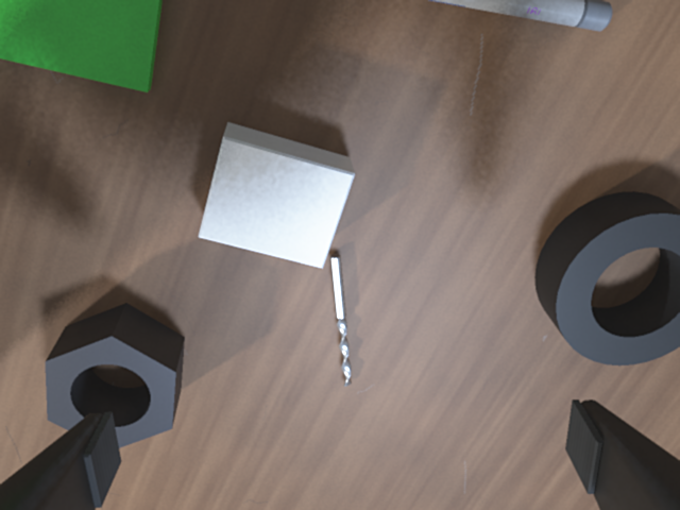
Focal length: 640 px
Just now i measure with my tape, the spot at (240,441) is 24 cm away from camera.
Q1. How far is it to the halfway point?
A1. 12 cm

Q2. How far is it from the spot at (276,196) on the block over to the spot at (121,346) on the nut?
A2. 6.7 cm

